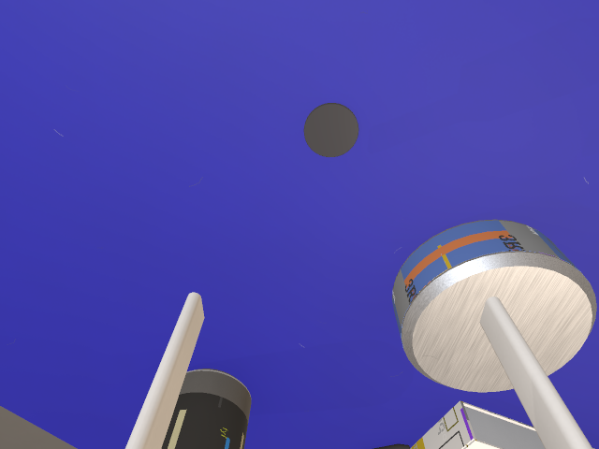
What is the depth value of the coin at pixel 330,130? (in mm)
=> 170 millimeters.
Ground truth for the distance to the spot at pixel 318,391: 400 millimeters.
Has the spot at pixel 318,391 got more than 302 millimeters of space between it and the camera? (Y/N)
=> Y.
